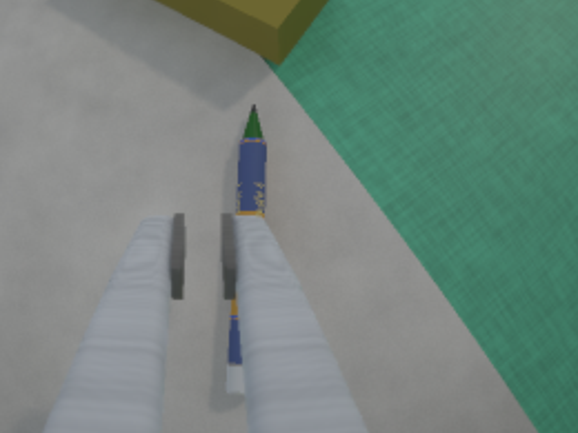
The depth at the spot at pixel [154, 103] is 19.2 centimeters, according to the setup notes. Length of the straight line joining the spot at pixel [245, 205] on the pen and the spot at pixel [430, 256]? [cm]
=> 7.1
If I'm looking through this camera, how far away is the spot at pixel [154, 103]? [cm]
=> 19.2
